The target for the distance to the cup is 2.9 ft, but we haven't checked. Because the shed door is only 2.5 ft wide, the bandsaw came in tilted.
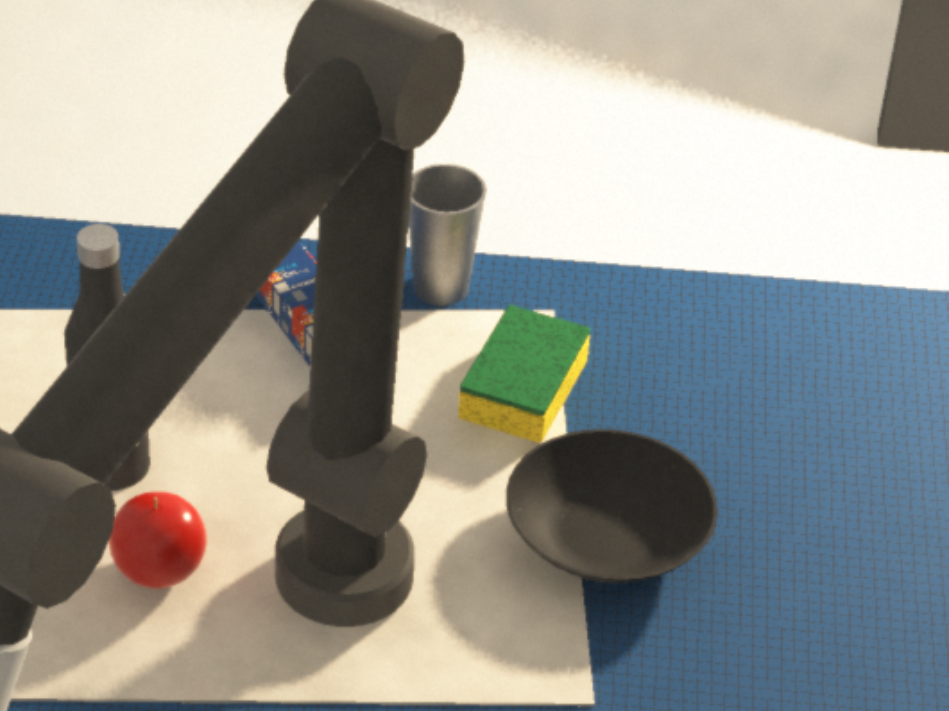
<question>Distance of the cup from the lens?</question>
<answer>7 ft</answer>
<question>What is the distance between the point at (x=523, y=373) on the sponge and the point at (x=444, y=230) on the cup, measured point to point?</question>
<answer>0.5 ft</answer>
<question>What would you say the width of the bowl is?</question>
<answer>0.5 ft</answer>
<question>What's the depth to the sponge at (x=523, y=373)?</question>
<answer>6.8 ft</answer>
